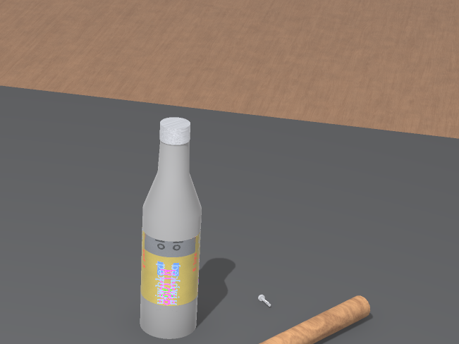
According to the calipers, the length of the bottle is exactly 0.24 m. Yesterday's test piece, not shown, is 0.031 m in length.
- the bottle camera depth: 1.4 m
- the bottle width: 0.06 m
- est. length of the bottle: 0.24 m
